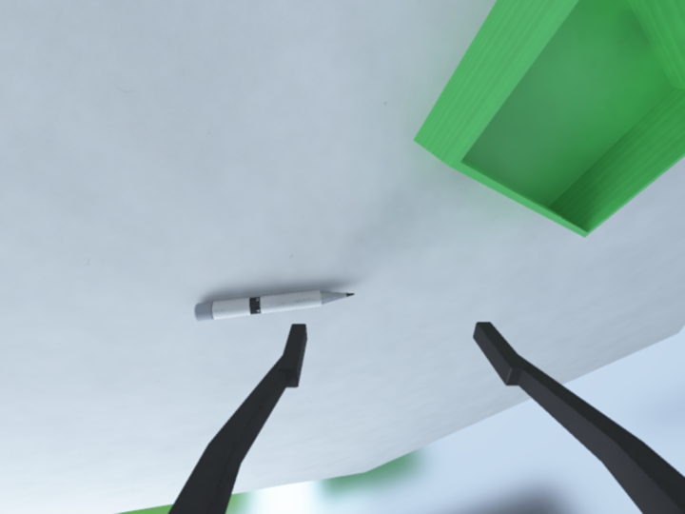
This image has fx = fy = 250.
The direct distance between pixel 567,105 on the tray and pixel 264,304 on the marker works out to 8.1 in.
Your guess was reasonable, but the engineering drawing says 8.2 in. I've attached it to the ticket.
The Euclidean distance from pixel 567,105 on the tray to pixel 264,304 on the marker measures 8.2 in.
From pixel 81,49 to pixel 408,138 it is 5 in.
